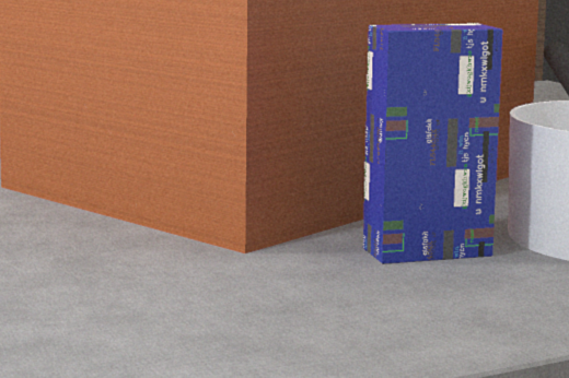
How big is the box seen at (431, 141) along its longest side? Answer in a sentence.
The longest visible dimension of the box seen at (431, 141) is 17 centimeters.

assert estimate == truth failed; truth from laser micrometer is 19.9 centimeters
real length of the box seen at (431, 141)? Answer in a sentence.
Along its longest axis, the box seen at (431, 141) measures 19.9 centimeters.

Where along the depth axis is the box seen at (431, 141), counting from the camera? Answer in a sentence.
Measured from the camera, the box seen at (431, 141) is 102.3 centimeters away.

